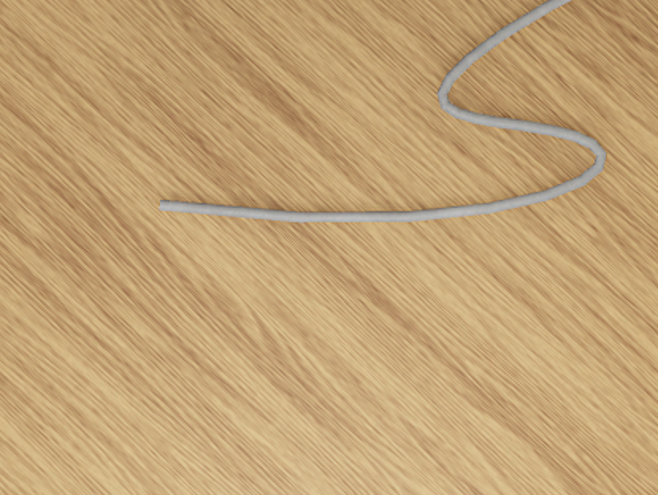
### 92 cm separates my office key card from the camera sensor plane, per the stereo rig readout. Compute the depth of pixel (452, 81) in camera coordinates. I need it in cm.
It's roughly 107.1 cm from the lens.

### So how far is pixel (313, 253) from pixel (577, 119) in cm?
Estimated: 18 cm.

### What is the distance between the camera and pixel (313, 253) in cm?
I'd say 107.3 cm.

